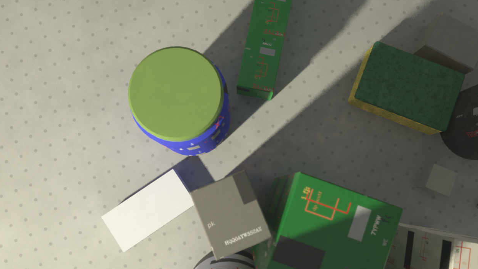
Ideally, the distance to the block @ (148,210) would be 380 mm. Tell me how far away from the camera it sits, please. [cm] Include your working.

Actual size: about 4.2 cm
Edge pixels: (137, 192), (160, 227)
Size in the image = sqrt((160 - 137)^2 + (227 - 192)^2) = 42 px
Focal length: about 460 px
Depth = focal length * actual size / size in the image = 460 * 4.2 / 42 = 46.0 cm
